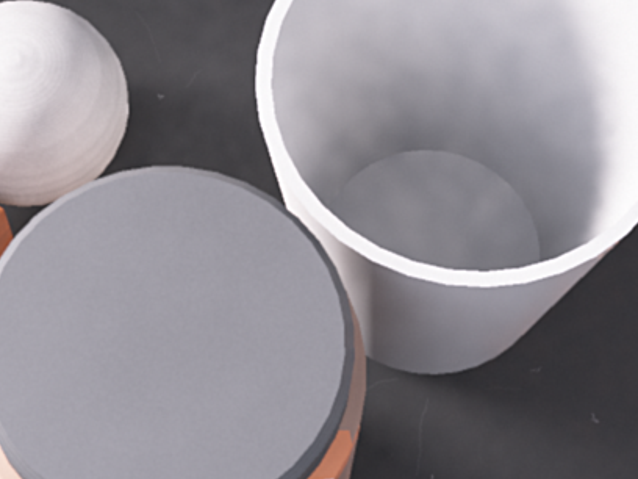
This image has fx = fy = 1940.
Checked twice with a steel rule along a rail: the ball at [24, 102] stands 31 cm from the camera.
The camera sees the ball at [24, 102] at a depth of 31 cm.
